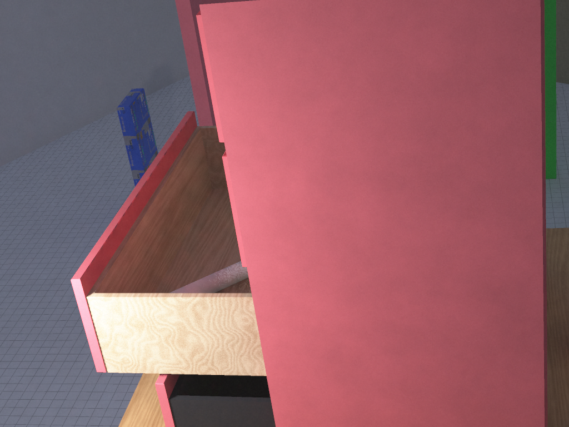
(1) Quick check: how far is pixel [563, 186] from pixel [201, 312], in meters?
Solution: About 2.776 metres, straight-line.
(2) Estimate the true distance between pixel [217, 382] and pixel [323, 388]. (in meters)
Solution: Approximately 0.292 metres.
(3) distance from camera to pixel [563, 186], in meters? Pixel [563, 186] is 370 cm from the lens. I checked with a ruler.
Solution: 3.7 metres, going by the figure you gave.
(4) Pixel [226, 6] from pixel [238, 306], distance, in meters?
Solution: Straight line: 0.366 metres.
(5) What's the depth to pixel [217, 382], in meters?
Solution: 1.4 metres.
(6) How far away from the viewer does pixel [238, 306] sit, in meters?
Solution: The depth is 1.135 metres.
